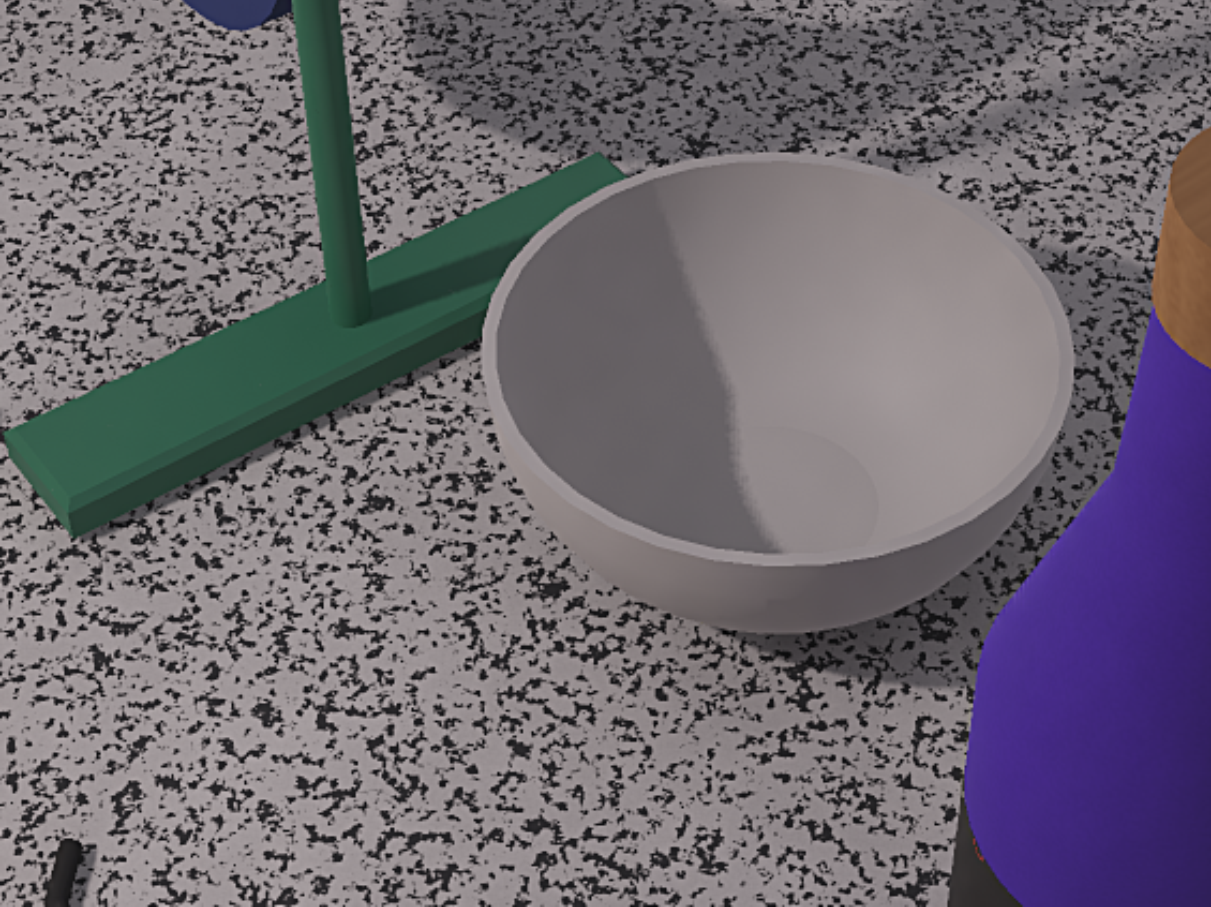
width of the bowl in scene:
120 mm
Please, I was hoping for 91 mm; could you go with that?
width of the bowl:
120 mm
